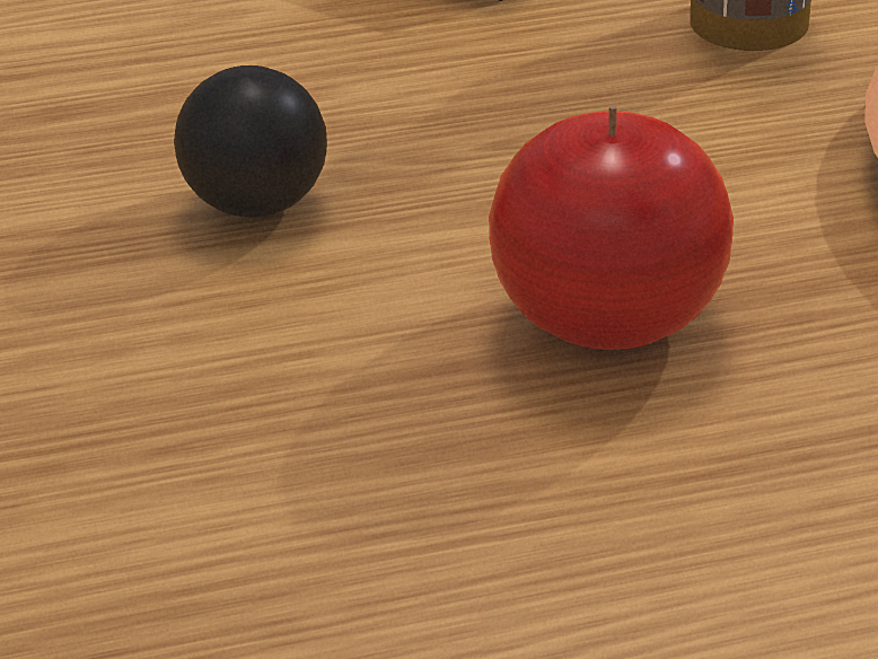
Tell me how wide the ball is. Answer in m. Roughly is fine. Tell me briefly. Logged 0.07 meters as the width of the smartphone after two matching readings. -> In reality, the ball is 0.06 meters wide.
